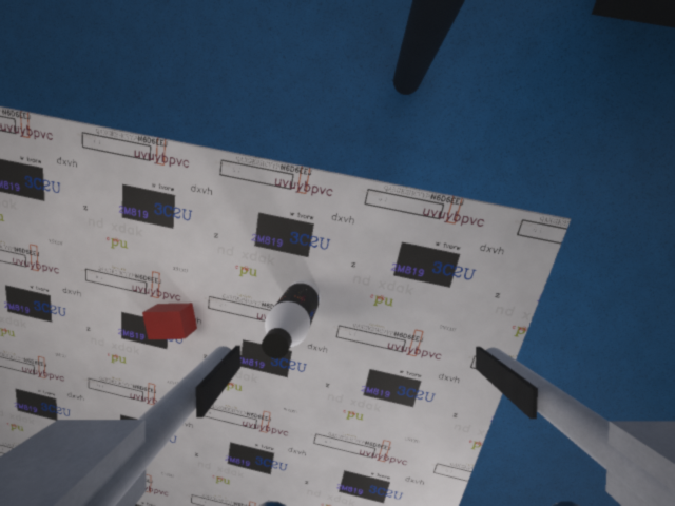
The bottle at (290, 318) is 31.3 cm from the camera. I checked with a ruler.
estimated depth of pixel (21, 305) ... 47.3 cm
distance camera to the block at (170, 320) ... 41.6 cm
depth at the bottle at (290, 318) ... 31.3 cm
